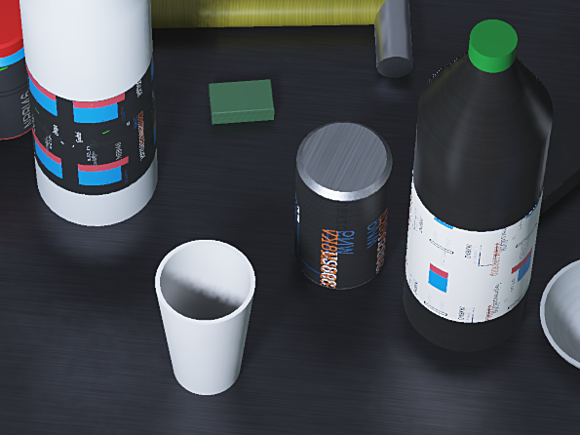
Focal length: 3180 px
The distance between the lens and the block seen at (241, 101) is 2.34 m.
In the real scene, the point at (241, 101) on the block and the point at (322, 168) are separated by 0.18 m, point to point.
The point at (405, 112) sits 2.35 m from the camera.
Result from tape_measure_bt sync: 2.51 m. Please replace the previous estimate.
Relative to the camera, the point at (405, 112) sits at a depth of 2.51 m.
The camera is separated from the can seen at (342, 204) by 2.32 m.
